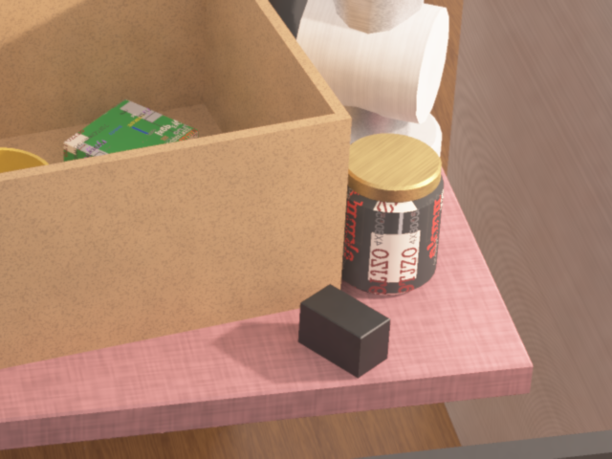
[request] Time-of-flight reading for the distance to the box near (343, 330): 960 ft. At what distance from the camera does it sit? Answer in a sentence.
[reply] Roughly 6.2 ft. The 960 ft figure must have the wrong number or unit.
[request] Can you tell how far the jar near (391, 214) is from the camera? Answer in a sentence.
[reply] The jar near (391, 214) sits about 6.3 ft away.
